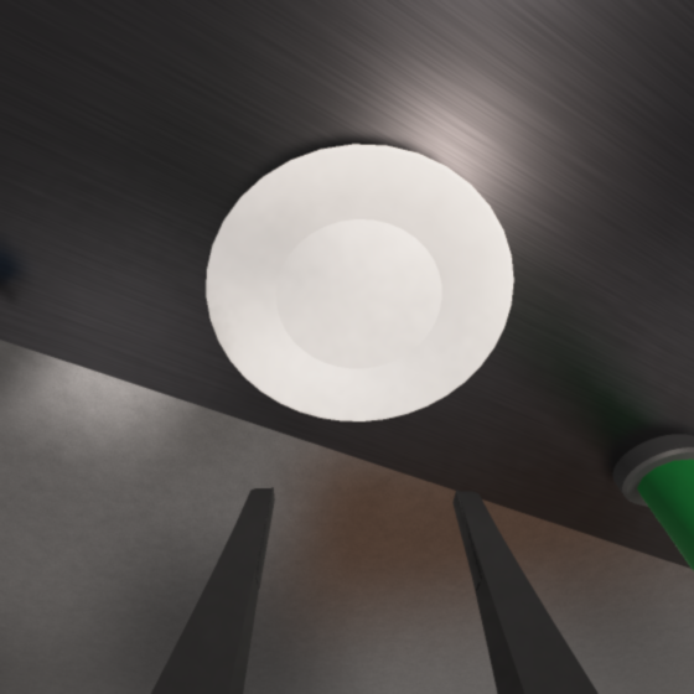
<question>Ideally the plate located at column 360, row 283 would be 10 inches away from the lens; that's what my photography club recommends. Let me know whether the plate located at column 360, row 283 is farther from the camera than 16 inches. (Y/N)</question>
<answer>N</answer>
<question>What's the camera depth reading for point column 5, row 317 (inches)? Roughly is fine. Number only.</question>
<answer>12</answer>
